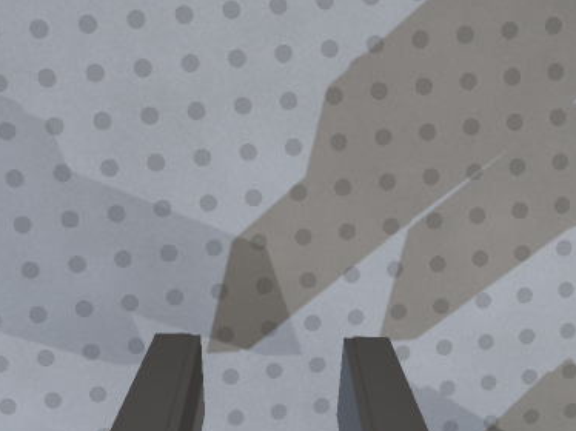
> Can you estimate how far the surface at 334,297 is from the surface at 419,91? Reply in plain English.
It comes to 4.9 centimetres.
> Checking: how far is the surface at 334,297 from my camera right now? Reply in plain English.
10.8 centimetres.
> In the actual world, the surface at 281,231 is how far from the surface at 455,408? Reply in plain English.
About 5.8 centimetres.
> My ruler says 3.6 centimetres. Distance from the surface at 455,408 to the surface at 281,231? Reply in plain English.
Straight line: 3.6 centimetres.
